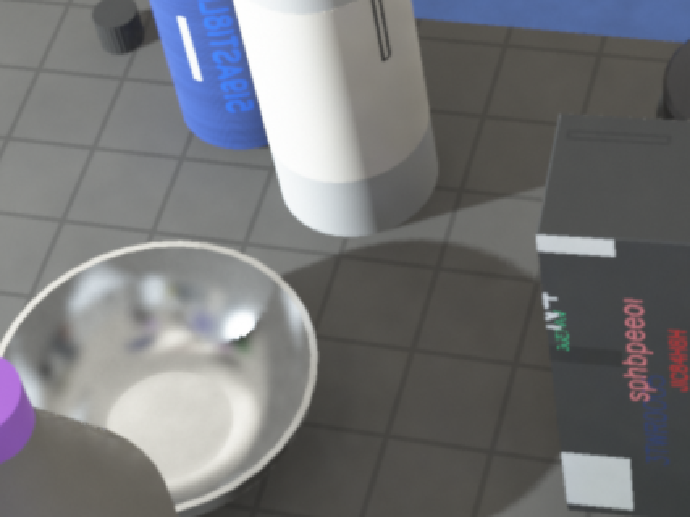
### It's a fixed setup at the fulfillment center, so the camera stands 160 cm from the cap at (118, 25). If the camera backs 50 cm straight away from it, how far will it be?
210 cm.

